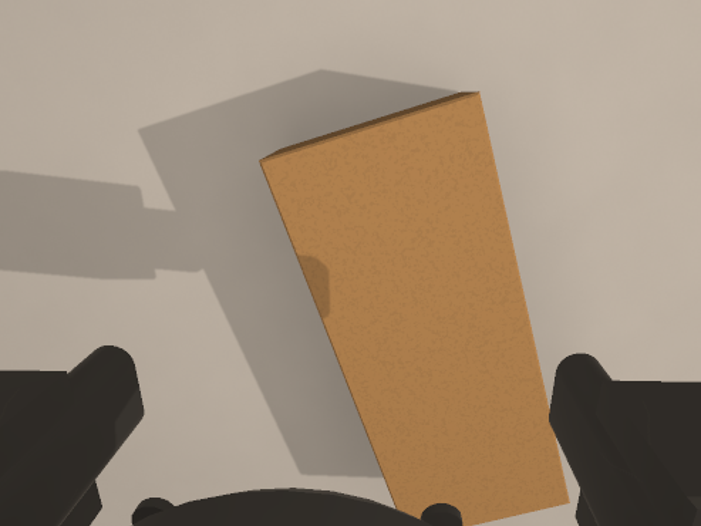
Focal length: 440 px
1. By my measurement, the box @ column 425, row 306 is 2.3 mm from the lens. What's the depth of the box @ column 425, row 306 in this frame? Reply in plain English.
Roughly 144 mm. The 2.3 mm figure must have the wrong number or unit.
